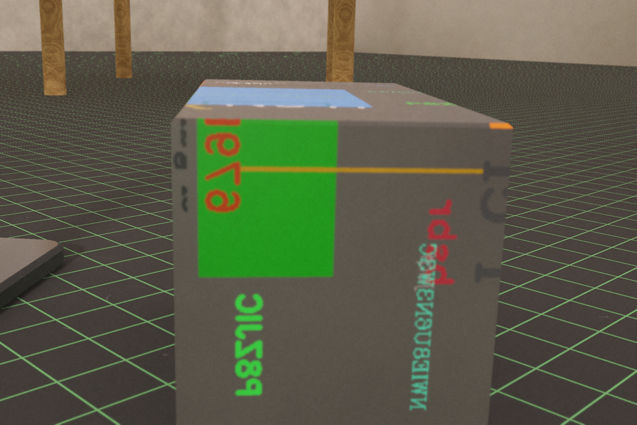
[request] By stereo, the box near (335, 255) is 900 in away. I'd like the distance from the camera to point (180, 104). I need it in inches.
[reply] Somewhere near 36.1 in.
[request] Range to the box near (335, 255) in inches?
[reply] That 900 in doesn't fit this picture. I'd estimate 5.7 in.
